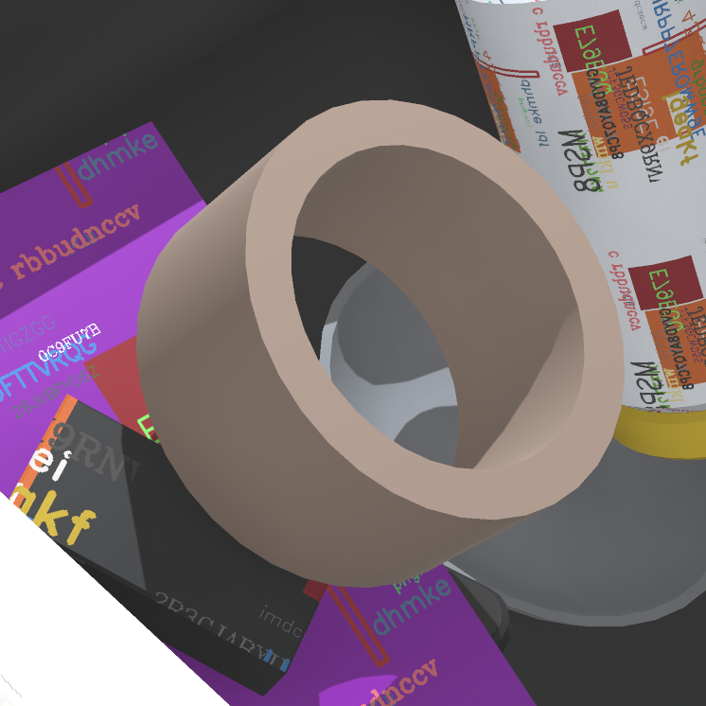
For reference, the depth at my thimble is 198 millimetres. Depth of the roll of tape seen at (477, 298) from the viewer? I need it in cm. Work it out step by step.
Actual size ≈ 10.9 cm
Edges: (202, 506), (562, 201)
Size in pixels = √((562 − 202)² + (506 − 201)²) = 472 px
Focal length ≈ 2410 px
Depth = focal length × actual size / size in pixels = 2410 × 10.9 / 472 = 55.7 cm
